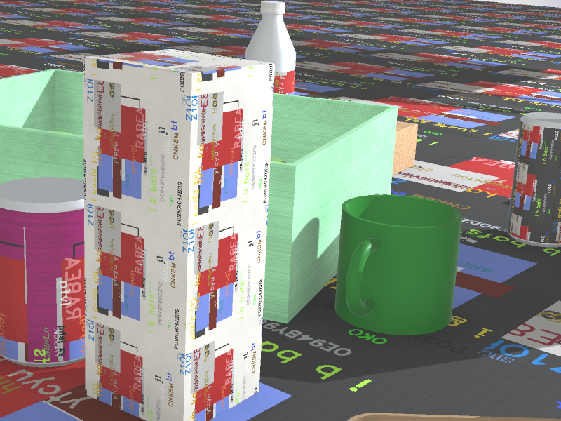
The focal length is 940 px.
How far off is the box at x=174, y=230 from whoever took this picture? About 50 centimetres
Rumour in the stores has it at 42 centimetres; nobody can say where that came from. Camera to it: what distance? About 50 centimetres
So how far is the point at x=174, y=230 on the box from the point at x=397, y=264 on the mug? About 22 centimetres
